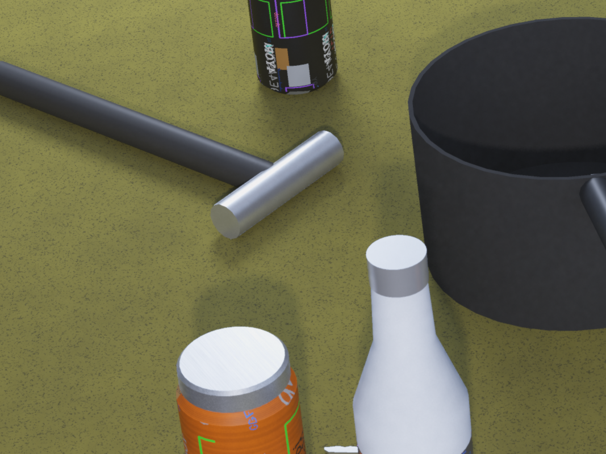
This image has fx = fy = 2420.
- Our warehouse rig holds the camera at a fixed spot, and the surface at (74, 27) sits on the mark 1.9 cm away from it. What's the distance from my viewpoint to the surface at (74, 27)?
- 1.9 cm can't be right. It looks like about 1.91 m.
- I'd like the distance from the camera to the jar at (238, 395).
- 1.26 m
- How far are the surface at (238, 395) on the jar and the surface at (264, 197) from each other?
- 0.39 m
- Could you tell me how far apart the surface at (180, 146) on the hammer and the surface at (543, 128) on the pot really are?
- 0.26 m
